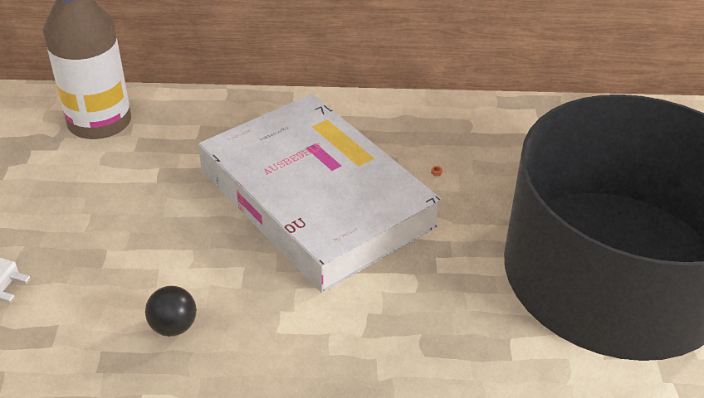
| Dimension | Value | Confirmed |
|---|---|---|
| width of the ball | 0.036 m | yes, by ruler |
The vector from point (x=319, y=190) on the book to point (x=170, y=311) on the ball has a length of 0.167 m.
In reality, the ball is 0.036 m wide.
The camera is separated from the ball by 0.622 m.
